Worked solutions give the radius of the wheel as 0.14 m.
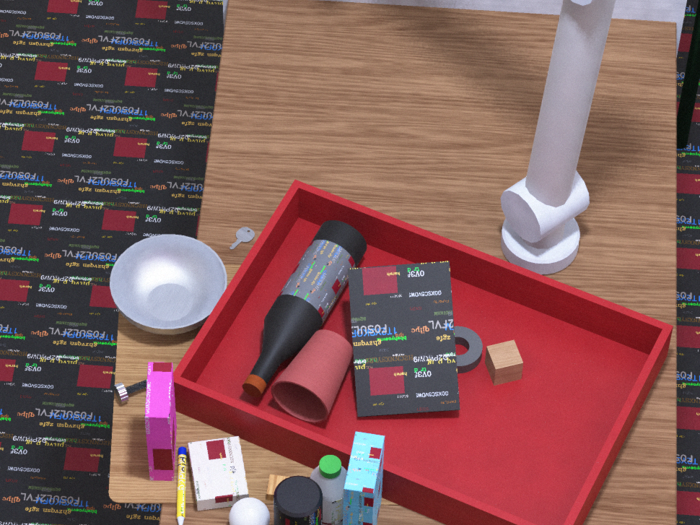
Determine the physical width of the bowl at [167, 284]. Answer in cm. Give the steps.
Distance ≈ 384.2 cm
Edge pixels: (122, 254), (211, 311)
Span in the image = √((211 - 122)² + (311 - 254)²) = 106 px
Focal length ≈ 2630 px
True span = distance × span in the image / focal length = 384.2 × 106 / 2630 = 15.5 cm
